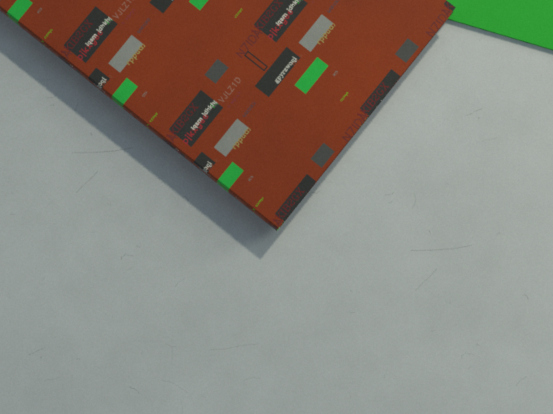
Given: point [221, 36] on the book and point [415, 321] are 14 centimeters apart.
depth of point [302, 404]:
72.1 centimeters
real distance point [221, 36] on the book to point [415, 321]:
14 centimeters
